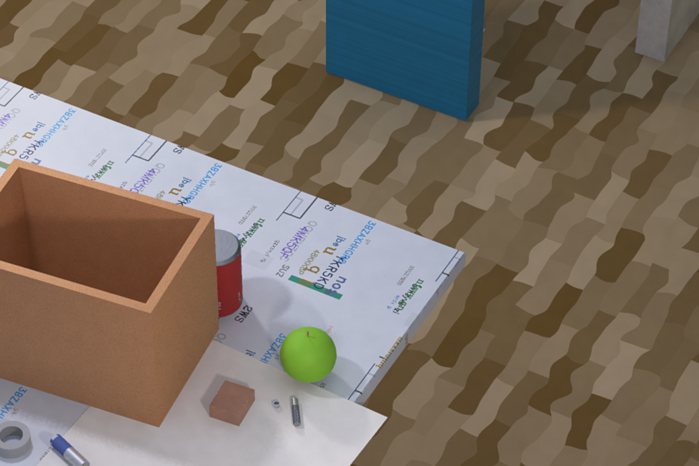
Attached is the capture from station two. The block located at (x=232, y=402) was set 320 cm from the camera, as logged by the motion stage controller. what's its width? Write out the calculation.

Distance from the camera ≈ 320.0 cm (your figure)
Endpoints: (215, 397), (249, 409)
Apparent size = √((249 - 215)² + (409 - 397)²) = 36 px
Focal length ≈ 2420 px
Real size = distance from the camera · apparent size / focal length = 320.0 · 36 / 2420 = 4.8 cm
